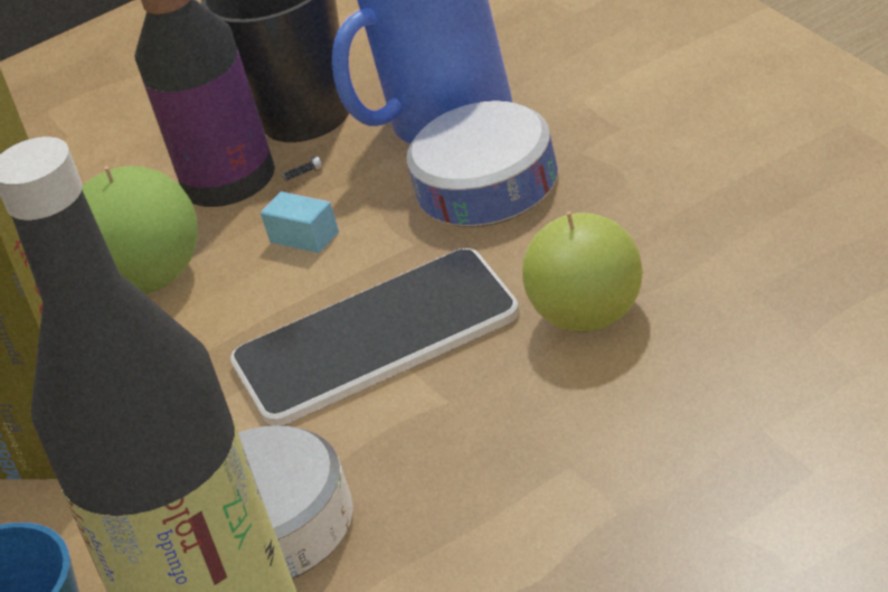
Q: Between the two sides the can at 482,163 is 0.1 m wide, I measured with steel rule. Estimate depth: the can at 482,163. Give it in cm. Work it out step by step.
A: Actual span ≈ 10.0 cm (from the question)
Edge pixels: (413, 181), (553, 146)
Span in the image = √((553 - 413)² + (181 - 146)²) = 144 px
Focal length ≈ 2180 px
Depth = focal length · actual span / span in the image = 2180 · 10.0 / 144 = 151.4 cm
